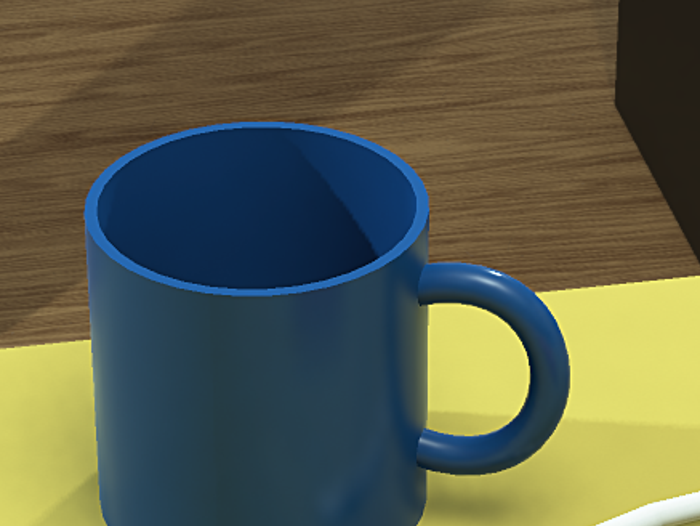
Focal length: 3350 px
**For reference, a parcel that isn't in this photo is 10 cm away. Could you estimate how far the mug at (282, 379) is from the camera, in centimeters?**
around 79.2 cm

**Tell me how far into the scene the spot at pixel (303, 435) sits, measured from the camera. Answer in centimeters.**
around 80.2 cm

